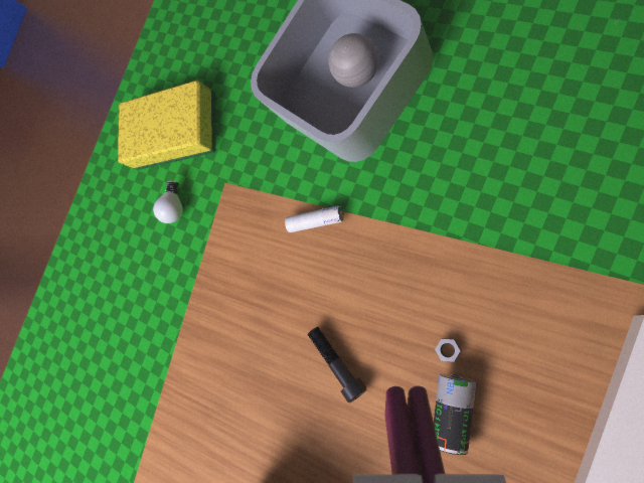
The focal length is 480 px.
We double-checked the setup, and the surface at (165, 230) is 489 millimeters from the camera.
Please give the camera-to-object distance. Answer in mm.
It's 489 millimeters away.

